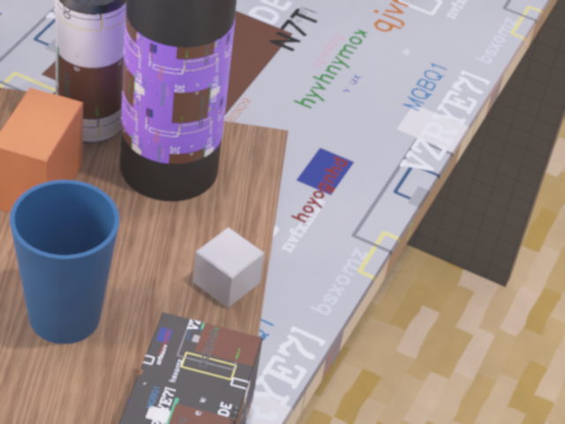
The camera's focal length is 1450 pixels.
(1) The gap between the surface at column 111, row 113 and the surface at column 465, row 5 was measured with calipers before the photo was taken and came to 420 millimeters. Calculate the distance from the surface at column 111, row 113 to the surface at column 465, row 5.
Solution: 420 millimeters.
